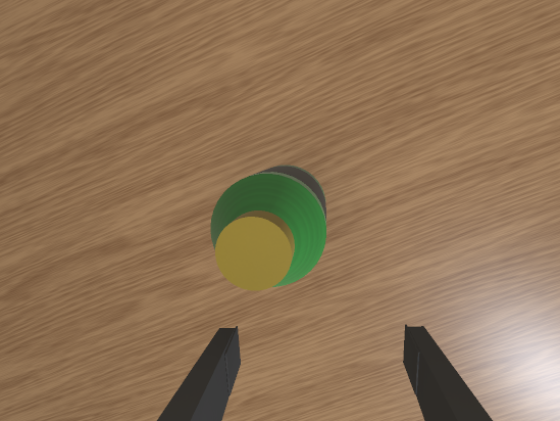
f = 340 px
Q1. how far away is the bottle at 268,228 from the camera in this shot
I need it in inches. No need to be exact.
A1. 5

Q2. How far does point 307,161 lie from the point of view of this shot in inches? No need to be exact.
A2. 9

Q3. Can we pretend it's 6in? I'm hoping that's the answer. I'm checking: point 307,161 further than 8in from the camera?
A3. Yes.

